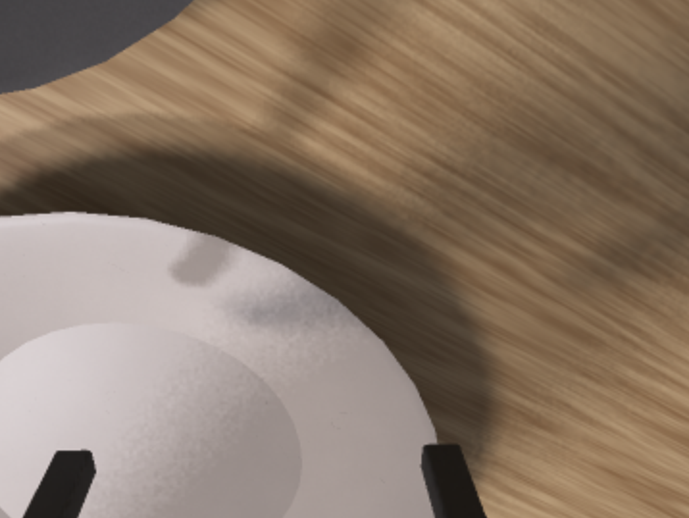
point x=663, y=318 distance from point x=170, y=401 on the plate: 15 cm
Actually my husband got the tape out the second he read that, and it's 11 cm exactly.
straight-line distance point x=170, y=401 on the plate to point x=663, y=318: 11 cm
